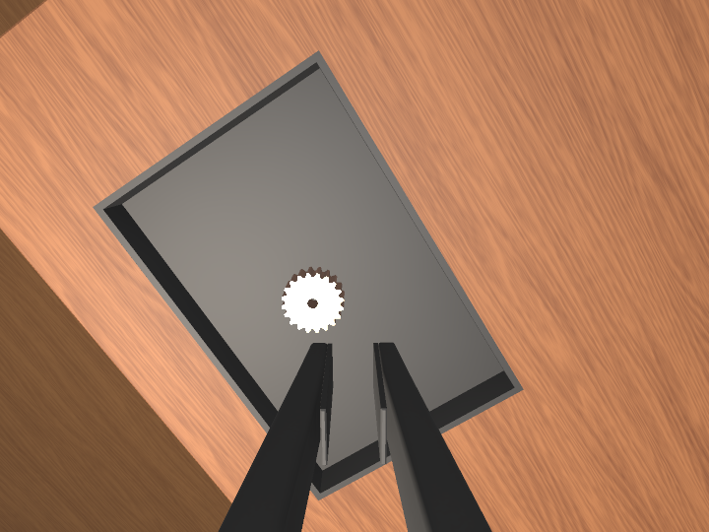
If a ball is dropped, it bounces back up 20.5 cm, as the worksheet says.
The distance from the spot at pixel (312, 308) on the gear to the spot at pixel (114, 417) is 129.8 cm.
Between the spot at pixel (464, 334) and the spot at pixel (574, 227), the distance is 10.5 cm.
